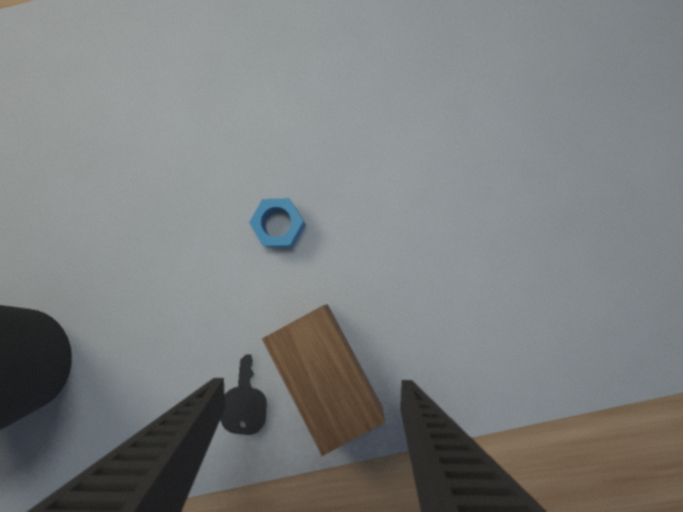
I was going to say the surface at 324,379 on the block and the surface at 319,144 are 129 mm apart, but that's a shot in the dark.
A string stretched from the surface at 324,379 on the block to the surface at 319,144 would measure 131 mm.
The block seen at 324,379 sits 221 mm from the camera.
